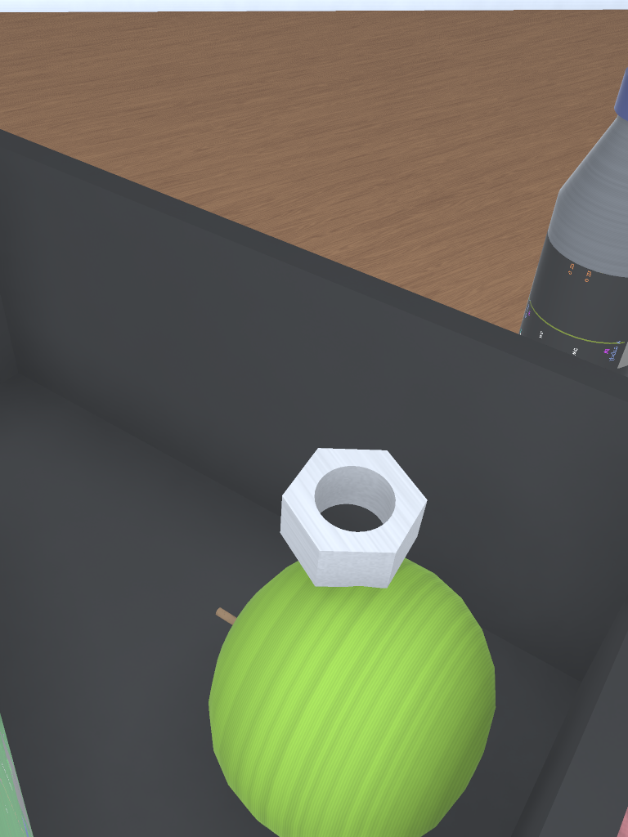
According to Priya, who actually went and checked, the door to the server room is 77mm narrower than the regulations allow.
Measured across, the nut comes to 36mm.
